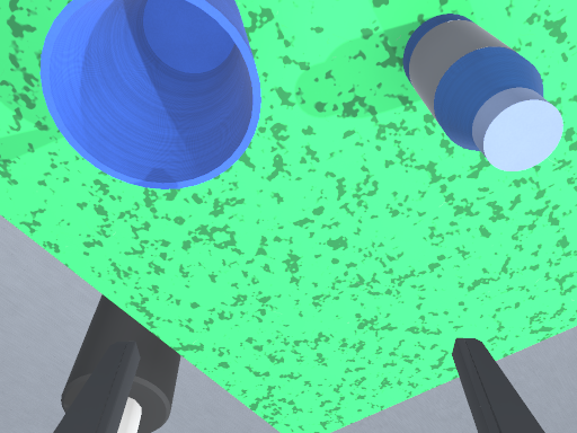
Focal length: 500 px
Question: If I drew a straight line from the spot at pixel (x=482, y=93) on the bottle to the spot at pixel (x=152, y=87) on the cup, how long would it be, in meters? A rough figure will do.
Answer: About 0.16 meters.

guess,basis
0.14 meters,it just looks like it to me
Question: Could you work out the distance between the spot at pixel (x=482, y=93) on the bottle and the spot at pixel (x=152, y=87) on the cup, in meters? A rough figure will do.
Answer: About 0.16 meters.

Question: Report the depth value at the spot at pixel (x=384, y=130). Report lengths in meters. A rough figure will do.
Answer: About 0.3 meters.

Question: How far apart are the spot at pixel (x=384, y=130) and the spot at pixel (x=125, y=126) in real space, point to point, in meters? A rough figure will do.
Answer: About 0.16 meters.

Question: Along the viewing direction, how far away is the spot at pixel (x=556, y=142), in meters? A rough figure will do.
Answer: About 0.19 meters.

